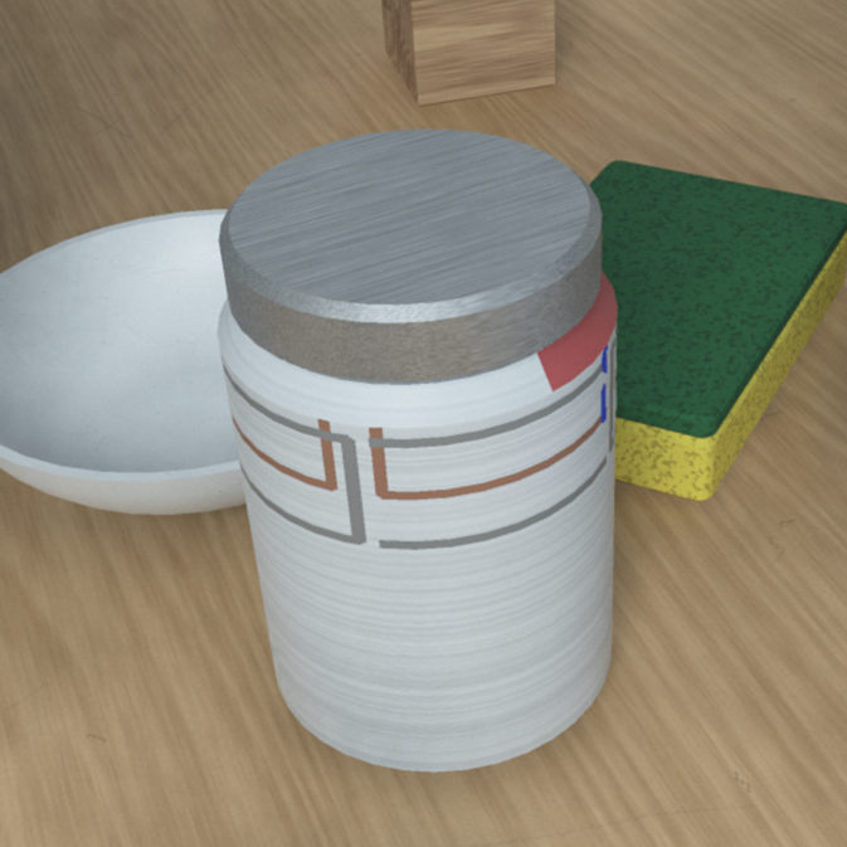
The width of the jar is 6.8 cm.
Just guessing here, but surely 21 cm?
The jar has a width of 6.8 cm.
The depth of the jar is 25.8 cm.
